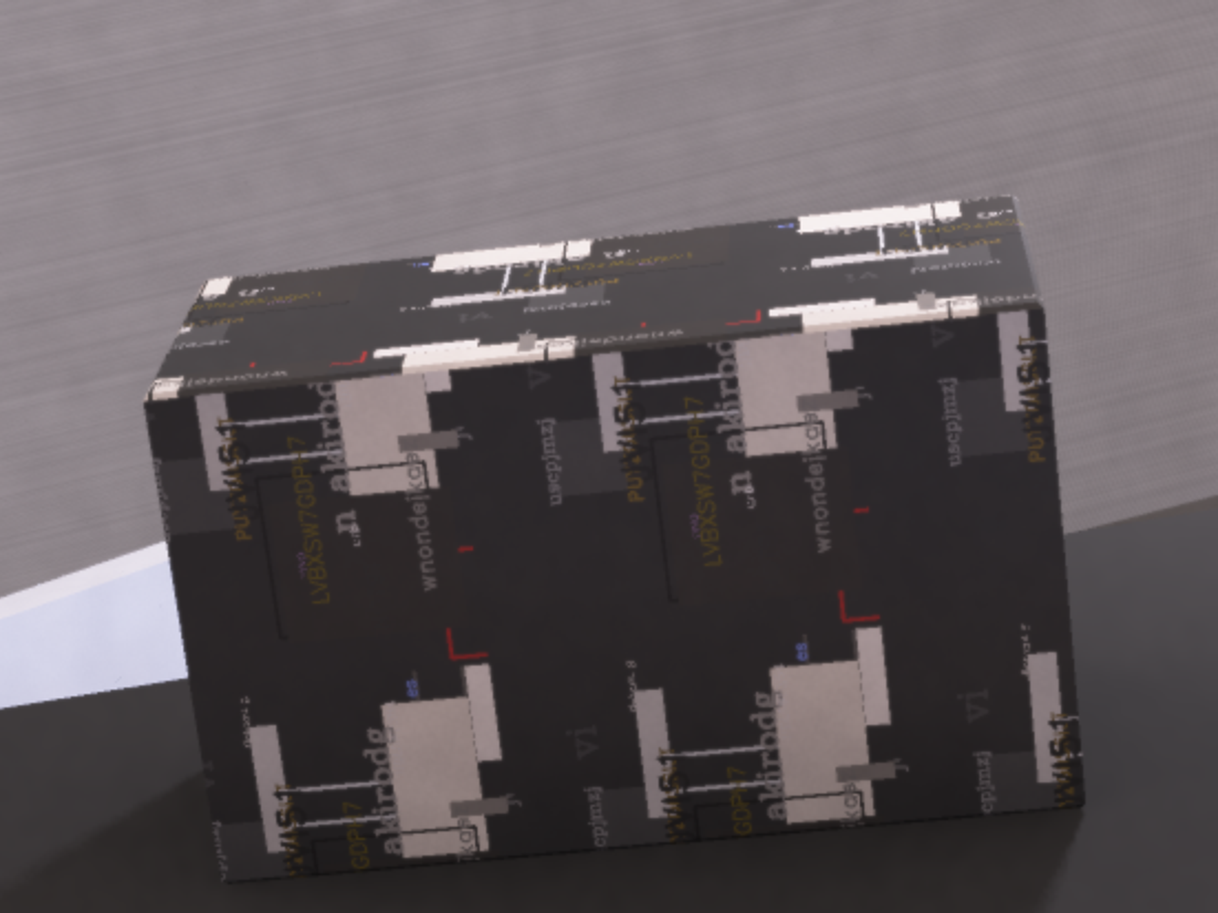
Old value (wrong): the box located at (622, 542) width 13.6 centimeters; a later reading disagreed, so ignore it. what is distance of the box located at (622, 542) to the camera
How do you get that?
Actual size ≈ 12.5 cm
Edge pixels: (173, 580), (1060, 500)
Apparent size = √((1060 − 173)² + (580 − 500)²) = 891 px
Focal length ≈ 3820 px
Distance from the camera = focal length × actual size / apparent size = 3820 × 12.5 / 891 = 53.6 cm
